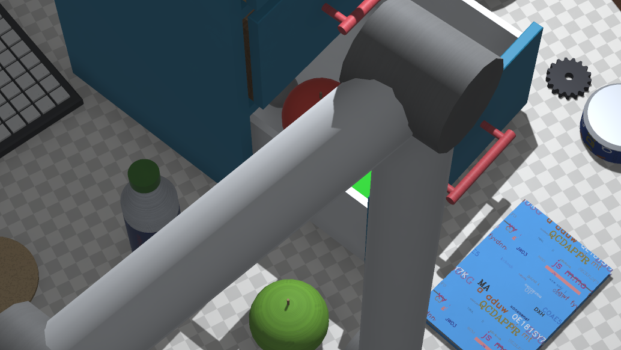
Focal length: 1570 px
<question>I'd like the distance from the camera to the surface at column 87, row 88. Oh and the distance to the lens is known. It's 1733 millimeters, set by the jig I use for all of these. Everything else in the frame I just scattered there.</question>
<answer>1733 millimeters</answer>
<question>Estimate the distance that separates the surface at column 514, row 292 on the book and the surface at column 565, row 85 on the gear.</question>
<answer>260 millimeters</answer>
